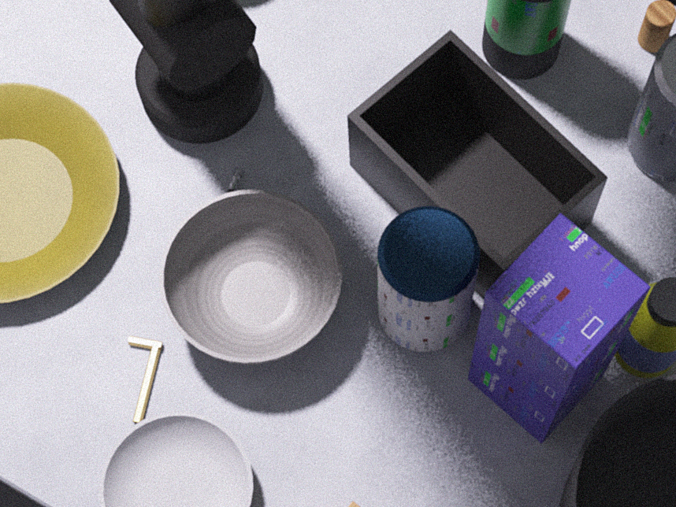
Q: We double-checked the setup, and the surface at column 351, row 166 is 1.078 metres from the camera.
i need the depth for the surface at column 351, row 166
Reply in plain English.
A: Relative to the camera, the surface at column 351, row 166 sits at a depth of 1.078 metres.
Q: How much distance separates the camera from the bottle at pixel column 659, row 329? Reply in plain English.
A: The camera is separated from the bottle at pixel column 659, row 329 by 0.934 metres.
